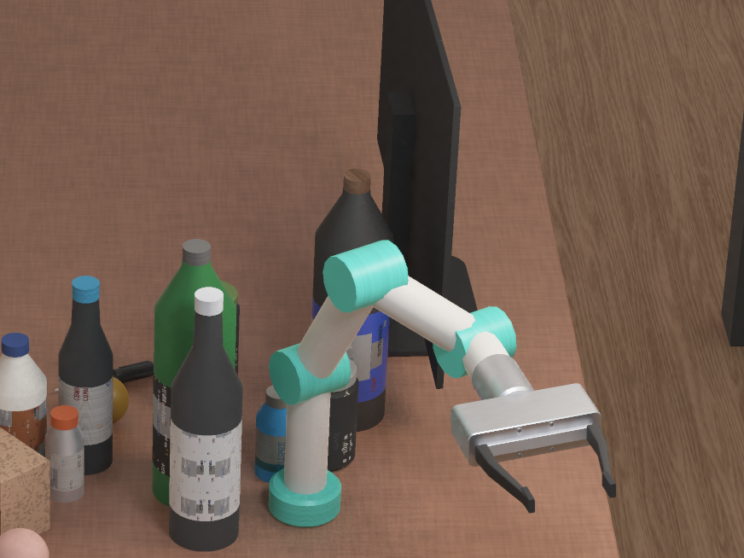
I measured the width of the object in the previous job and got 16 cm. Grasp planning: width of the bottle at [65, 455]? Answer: 4 cm
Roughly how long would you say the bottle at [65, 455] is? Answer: 11 cm
